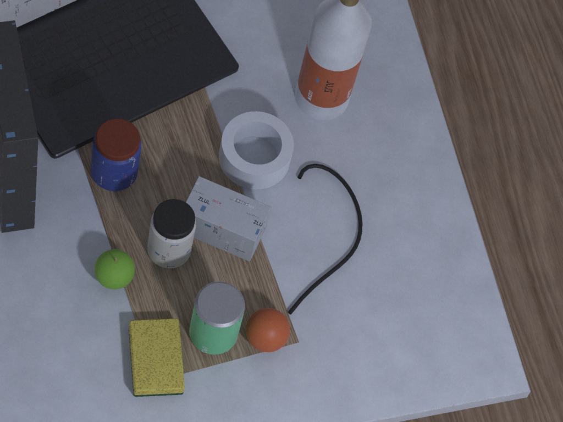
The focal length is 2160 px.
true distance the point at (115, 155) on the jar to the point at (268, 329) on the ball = 35 cm
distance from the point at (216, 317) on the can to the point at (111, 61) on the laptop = 52 cm
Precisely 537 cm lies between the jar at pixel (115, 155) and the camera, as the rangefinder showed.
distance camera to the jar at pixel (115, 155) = 537 cm
